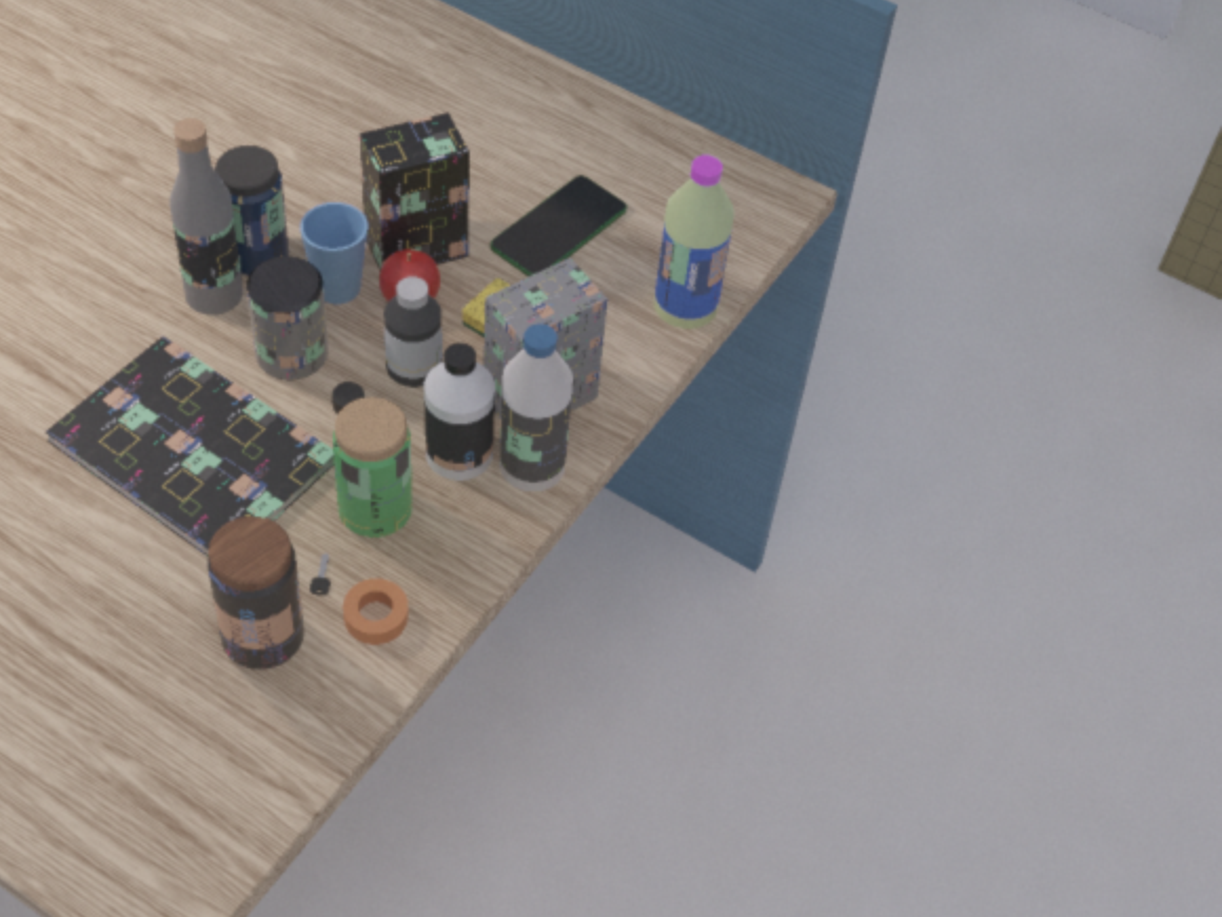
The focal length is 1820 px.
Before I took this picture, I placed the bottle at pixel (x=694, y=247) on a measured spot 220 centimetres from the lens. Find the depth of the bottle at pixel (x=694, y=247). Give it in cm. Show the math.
Distance from the camera = 220.0 cm (your figure)
There's nothing to calculate: the depth is 220.0 cm.
